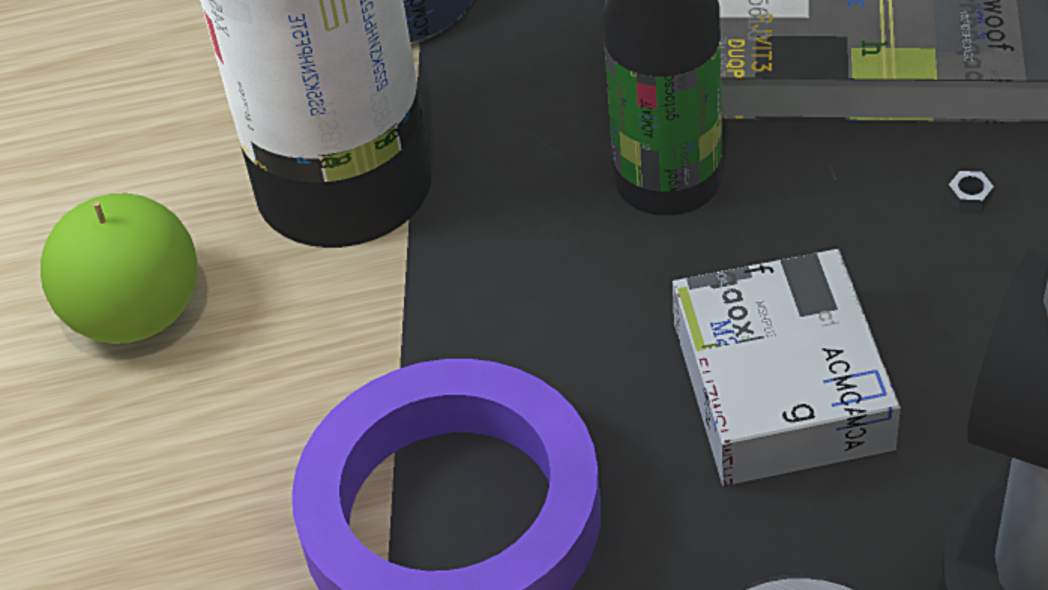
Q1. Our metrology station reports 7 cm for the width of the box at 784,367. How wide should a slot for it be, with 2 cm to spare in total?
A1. 9 cm

